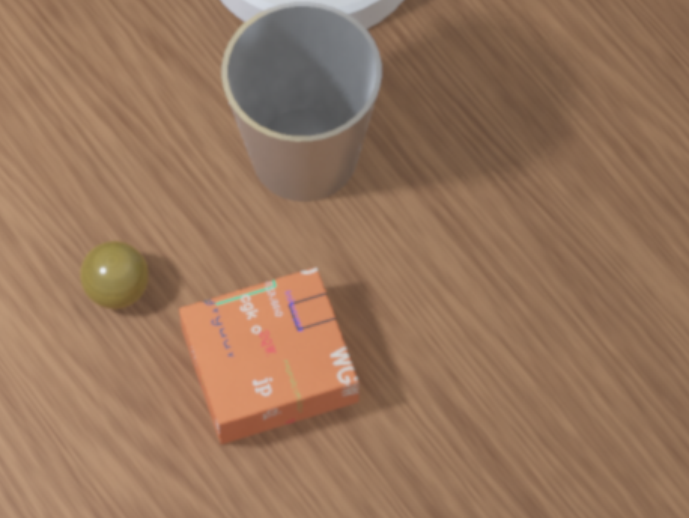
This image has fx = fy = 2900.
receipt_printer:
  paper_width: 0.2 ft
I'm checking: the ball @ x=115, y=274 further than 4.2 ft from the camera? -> Yes
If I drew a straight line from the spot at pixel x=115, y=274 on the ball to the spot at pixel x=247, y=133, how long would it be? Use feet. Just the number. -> 0.4
